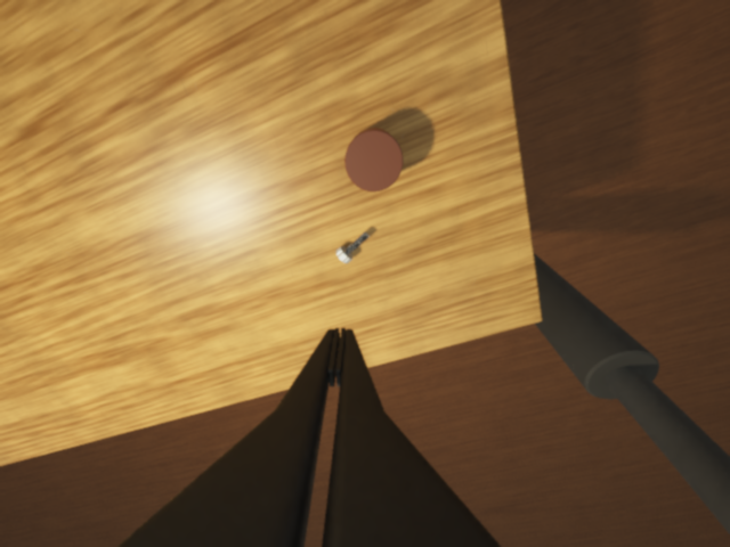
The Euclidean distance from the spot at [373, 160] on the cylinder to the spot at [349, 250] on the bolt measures 10 centimeters.
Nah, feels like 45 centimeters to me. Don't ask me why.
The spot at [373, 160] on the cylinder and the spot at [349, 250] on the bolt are 10 centimeters apart.
